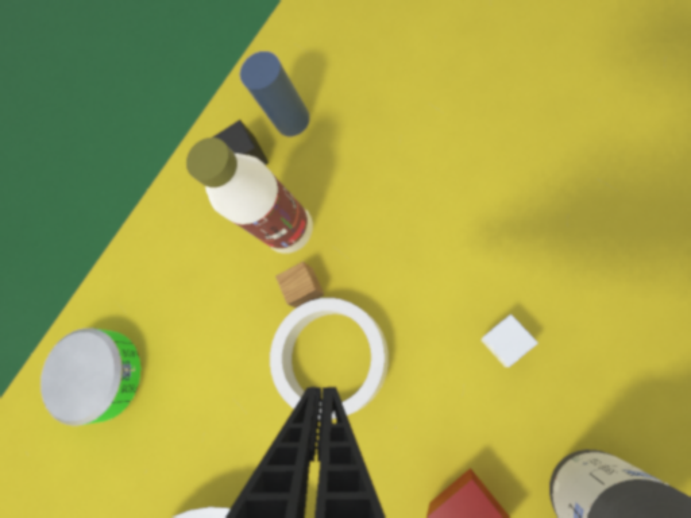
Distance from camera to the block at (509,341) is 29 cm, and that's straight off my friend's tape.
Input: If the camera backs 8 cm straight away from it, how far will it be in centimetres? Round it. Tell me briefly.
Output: That would be 37 cm.
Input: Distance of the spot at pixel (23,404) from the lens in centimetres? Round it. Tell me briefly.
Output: The depth is 39 cm.
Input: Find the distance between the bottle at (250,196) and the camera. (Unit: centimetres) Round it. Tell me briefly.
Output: That's 27 cm.
